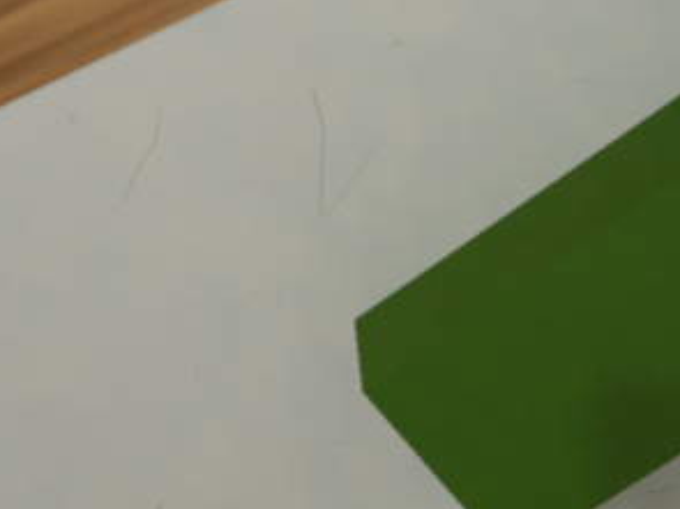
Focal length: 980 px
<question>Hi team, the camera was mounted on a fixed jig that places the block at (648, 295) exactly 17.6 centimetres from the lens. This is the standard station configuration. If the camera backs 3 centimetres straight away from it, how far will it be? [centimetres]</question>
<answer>20.6 centimetres</answer>
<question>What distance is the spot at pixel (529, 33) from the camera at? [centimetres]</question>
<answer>roughly 18.9 centimetres</answer>
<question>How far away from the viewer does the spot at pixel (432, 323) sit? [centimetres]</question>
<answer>roughly 18.5 centimetres</answer>
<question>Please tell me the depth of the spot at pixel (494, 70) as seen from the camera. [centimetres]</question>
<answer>roughly 19.2 centimetres</answer>
